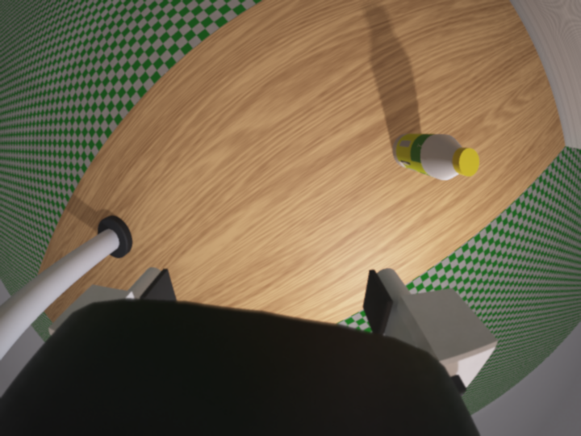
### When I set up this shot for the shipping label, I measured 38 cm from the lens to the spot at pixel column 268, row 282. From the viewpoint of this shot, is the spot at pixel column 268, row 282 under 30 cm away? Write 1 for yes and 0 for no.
0

